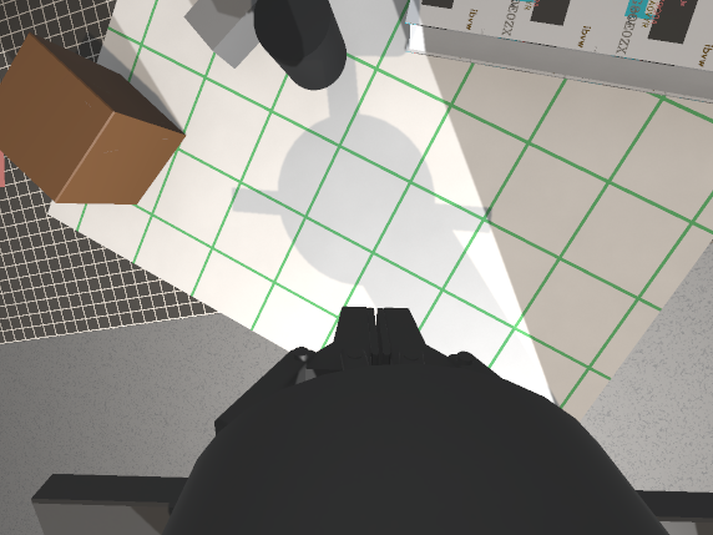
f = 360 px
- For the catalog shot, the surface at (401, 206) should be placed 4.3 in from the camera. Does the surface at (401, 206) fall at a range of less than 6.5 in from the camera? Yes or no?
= No
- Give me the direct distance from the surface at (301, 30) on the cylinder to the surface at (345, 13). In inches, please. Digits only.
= 2.2
